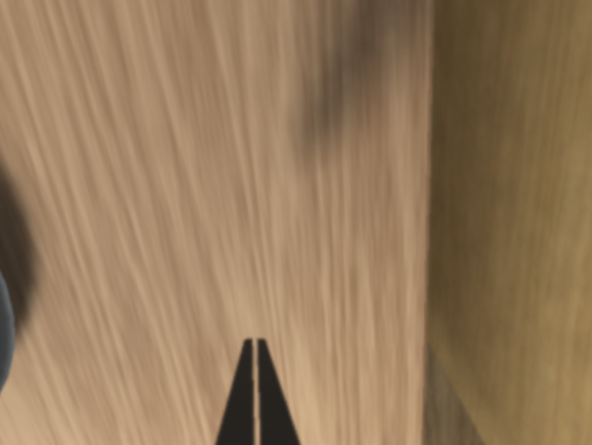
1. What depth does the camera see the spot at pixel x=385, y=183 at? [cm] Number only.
17.4
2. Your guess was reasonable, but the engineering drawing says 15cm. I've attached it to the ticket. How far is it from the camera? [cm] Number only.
15
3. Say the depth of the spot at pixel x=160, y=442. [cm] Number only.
18.9
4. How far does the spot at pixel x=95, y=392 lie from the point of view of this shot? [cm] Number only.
17.4
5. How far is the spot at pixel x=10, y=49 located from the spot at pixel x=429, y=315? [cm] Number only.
93.2
